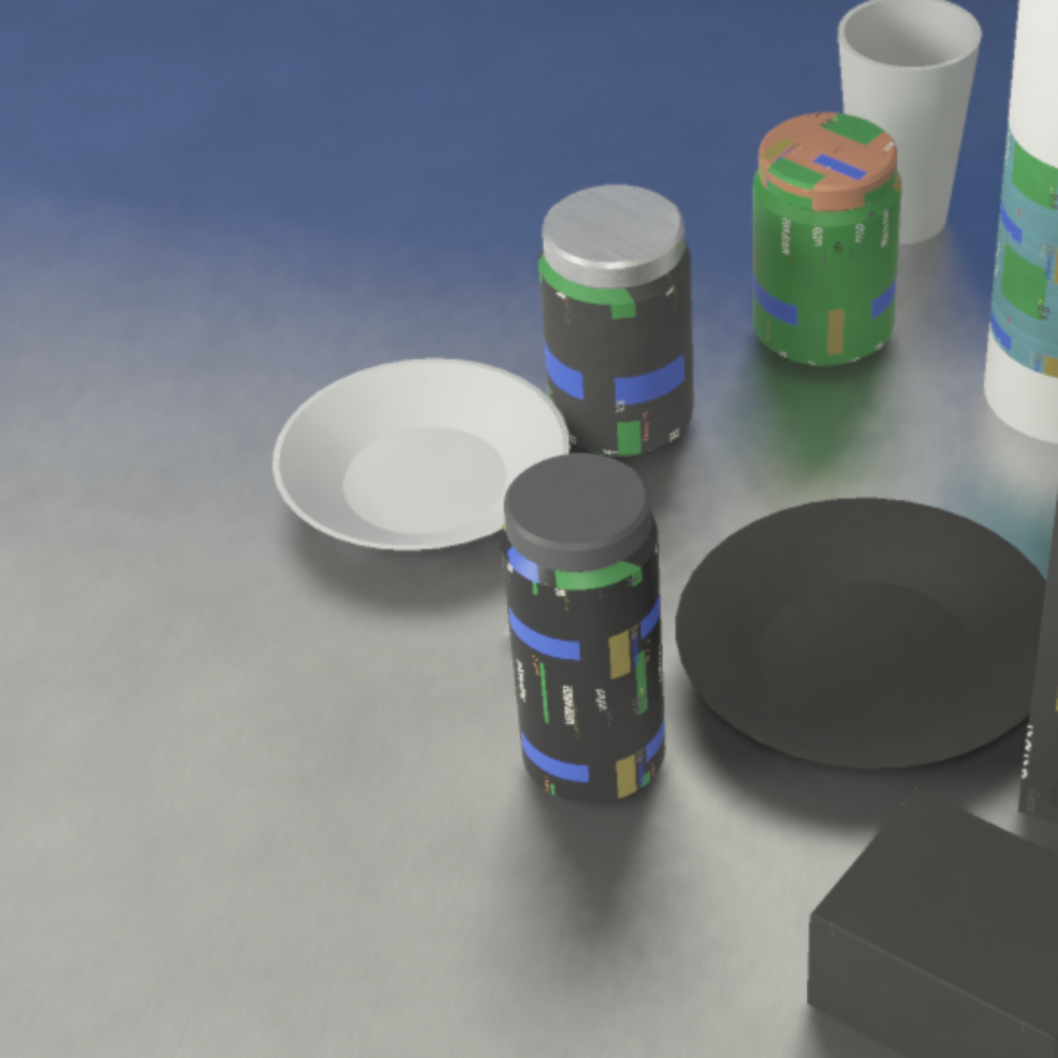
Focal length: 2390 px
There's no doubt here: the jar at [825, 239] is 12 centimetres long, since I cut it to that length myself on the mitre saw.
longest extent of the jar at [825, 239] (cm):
12
